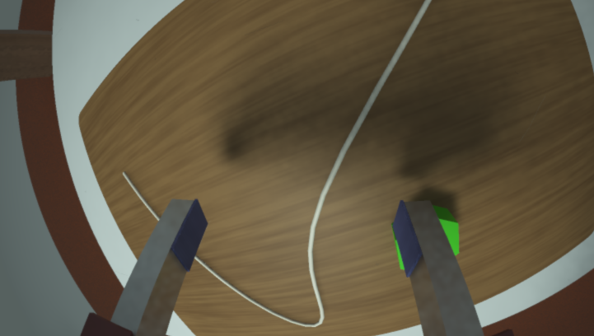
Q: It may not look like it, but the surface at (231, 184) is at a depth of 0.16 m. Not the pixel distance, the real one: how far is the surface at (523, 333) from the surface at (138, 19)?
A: It comes to 2.553 m.
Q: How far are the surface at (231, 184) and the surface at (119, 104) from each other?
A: It comes to 0.133 m.
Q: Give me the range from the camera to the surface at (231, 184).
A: 0.16 m from the camera.
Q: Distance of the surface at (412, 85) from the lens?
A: 0.117 m.
